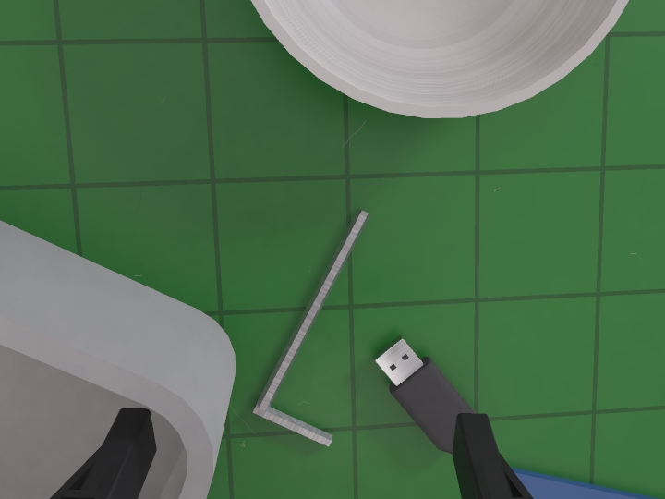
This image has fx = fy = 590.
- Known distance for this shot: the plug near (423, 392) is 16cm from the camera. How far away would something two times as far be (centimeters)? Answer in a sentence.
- It works out to 32cm.
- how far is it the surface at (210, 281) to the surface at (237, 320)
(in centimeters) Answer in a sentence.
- It comes to 1.3cm.
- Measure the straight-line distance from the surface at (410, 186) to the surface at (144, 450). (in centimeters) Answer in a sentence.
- I get 9.1cm.
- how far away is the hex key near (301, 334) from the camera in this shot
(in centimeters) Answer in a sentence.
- The camera is 15.9cm from the hex key near (301, 334).
